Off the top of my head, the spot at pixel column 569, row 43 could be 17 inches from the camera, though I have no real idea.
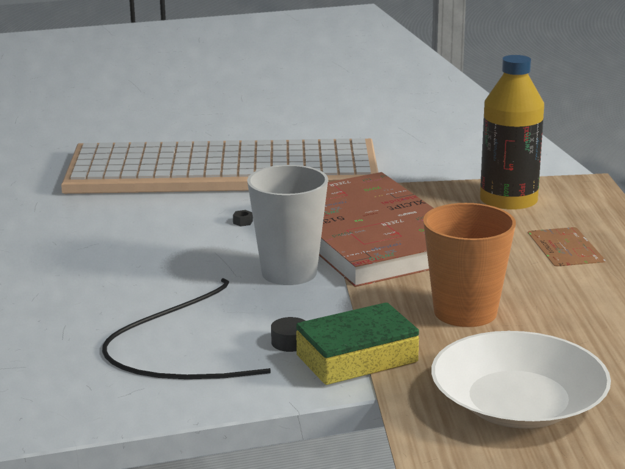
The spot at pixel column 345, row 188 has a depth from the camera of 56.5 inches.
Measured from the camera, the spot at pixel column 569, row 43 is 192.2 inches away.
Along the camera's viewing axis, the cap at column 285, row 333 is 45.3 inches out.
